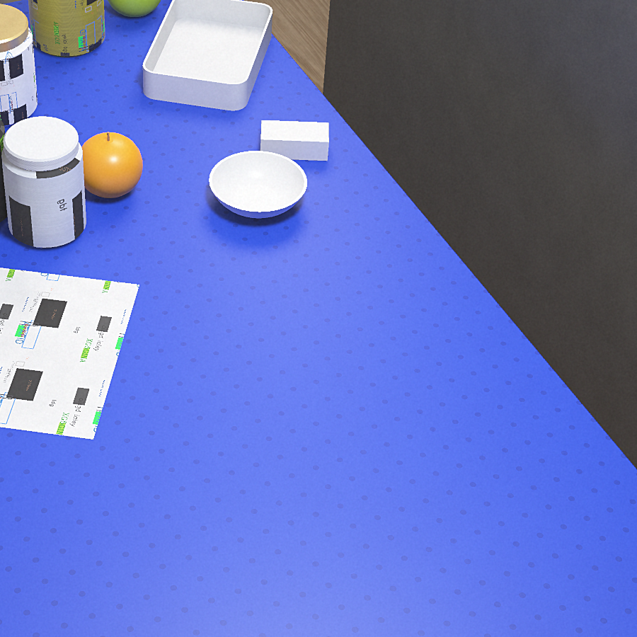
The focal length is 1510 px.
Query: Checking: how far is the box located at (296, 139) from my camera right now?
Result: 164 cm.
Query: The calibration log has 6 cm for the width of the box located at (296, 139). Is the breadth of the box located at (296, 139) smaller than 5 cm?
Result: Nope.
